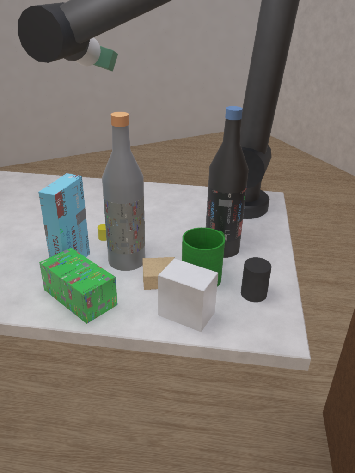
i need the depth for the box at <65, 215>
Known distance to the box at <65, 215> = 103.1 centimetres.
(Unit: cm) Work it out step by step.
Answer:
Depth ≈ 103.1 cm, as given
So the depth is 103.1 cm.
